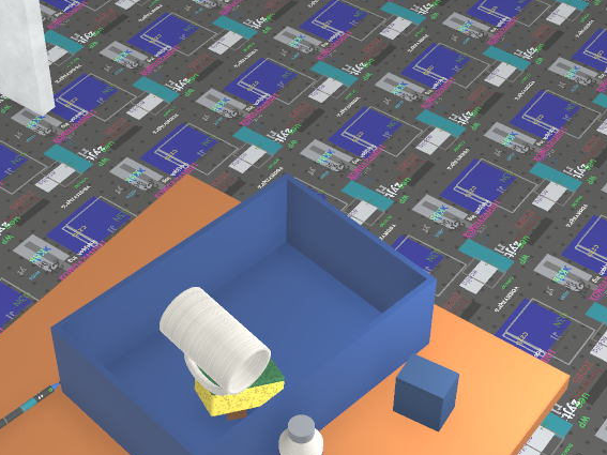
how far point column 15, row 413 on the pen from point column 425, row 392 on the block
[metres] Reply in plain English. Going straight from point column 15, row 413 on the pen to point column 425, row 392 on the block covers 0.49 meters.
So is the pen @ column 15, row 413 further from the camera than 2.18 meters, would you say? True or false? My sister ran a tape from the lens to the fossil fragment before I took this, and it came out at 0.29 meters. False
